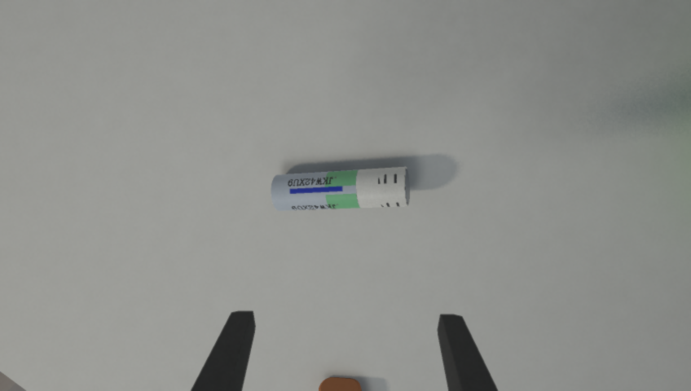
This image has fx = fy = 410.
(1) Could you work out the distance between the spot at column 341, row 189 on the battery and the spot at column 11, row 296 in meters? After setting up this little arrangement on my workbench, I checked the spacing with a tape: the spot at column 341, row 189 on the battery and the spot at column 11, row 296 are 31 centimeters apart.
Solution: 0.31
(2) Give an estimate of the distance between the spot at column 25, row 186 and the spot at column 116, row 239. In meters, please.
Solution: 0.063
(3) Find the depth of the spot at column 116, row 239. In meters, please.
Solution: 0.264
